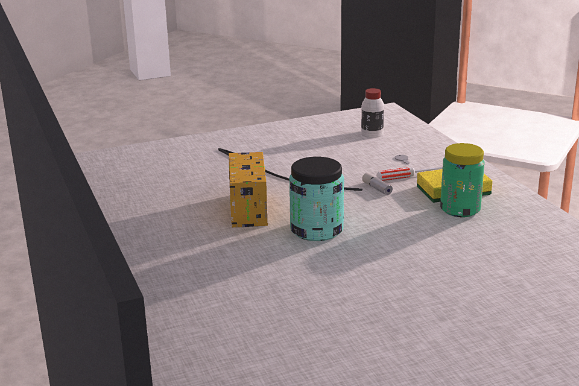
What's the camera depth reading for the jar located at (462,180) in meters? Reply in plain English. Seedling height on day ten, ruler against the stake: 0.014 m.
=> 1.41 m from the camera.
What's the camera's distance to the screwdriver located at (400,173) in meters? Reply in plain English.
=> Somewhere near 1.58 m.
